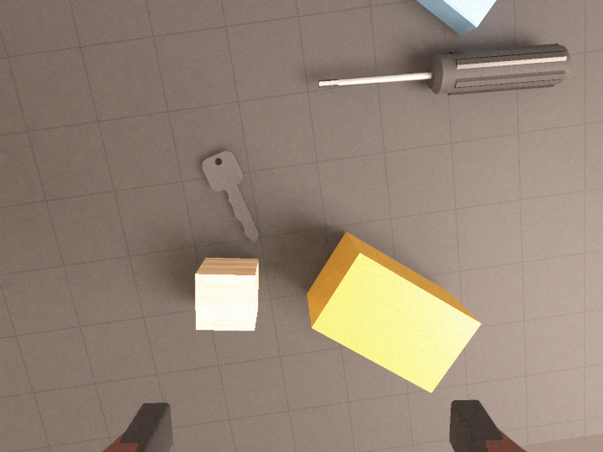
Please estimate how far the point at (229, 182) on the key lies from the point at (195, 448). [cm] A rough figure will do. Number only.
17
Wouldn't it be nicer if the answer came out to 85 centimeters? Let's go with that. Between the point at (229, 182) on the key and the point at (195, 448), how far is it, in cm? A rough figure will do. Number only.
17
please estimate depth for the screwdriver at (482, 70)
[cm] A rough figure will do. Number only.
21
